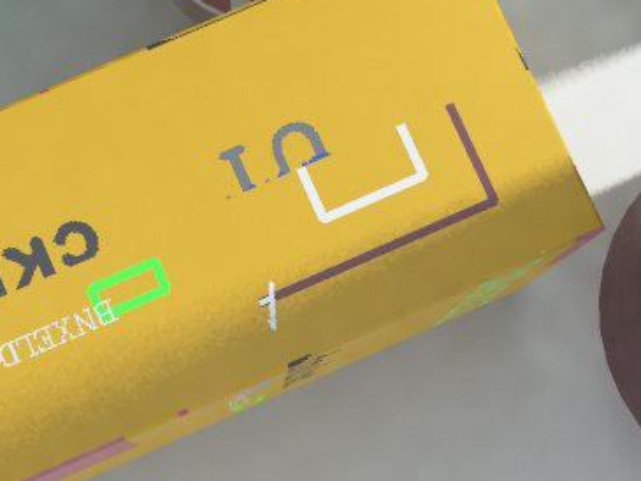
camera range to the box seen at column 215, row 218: 23 cm
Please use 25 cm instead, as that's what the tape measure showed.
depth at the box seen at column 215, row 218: 25 cm
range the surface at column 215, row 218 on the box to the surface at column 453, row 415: 10 cm
